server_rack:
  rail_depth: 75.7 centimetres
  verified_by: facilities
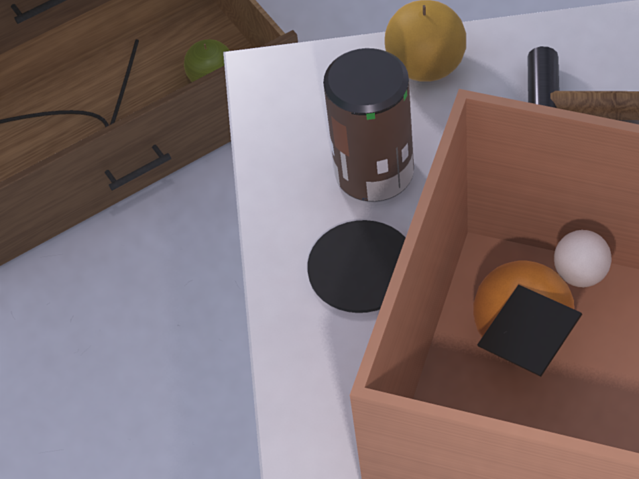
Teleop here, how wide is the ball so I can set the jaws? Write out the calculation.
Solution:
Depth ≈ 112.6 cm
Opposite edges: (554, 258), (611, 258)
Span in the image = 611 - 554 = 57 px
Focal length ≈ 1520 px
True span = depth × span in the image / focal length = 112.6 × 57 / 1520 = 4.2 cm
